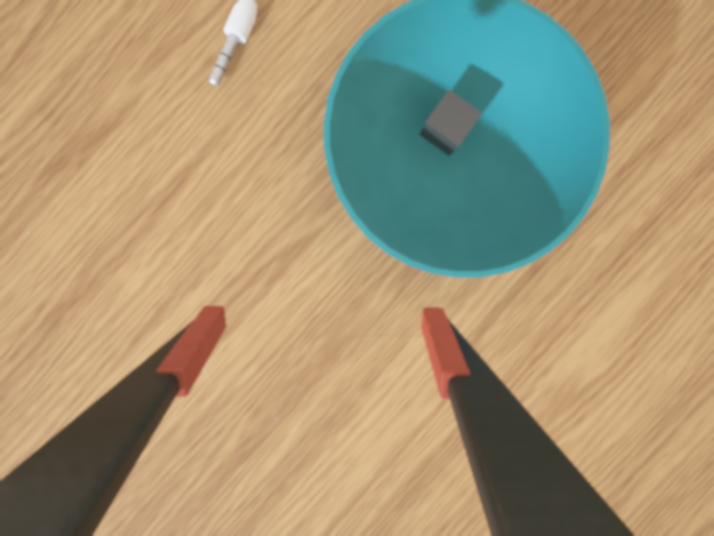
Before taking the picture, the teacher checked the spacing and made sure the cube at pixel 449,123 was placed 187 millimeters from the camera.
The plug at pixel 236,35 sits 200 millimeters from the camera.
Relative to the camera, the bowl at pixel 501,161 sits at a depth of 205 millimeters.
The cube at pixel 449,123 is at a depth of 187 millimeters.
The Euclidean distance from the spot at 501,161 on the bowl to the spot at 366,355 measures 110 millimeters.
